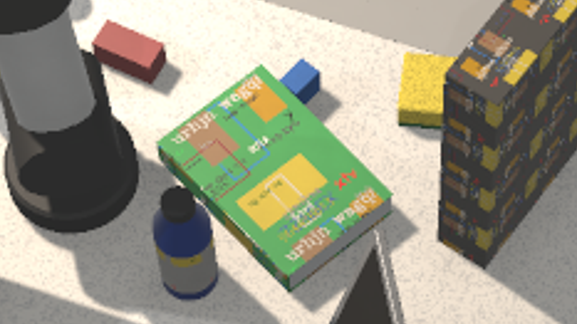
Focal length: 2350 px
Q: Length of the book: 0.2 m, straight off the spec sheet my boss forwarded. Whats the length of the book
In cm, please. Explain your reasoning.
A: Physical size ≈ 20.0 cm (your figure)
So the length is 20.0 cm.
